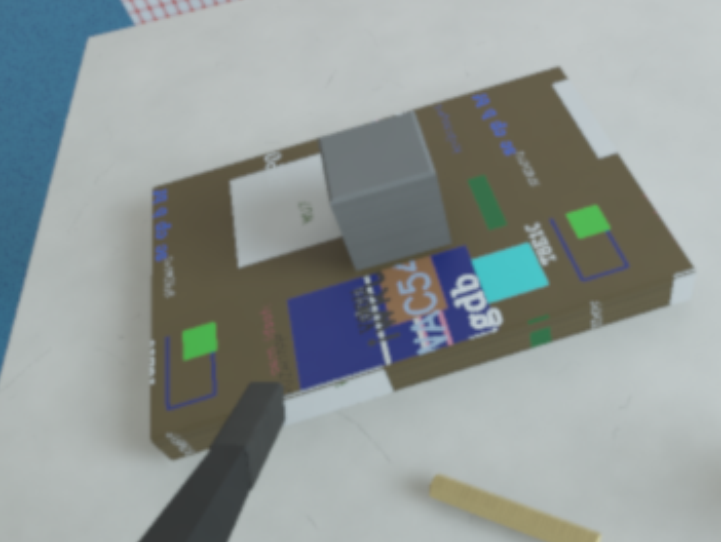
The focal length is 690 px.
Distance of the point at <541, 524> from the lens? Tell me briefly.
That's 8 inches.
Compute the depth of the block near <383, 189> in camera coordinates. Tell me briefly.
9.7 inches from the camera.
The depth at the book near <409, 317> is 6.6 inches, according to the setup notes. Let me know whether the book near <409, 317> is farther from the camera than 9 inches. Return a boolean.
false
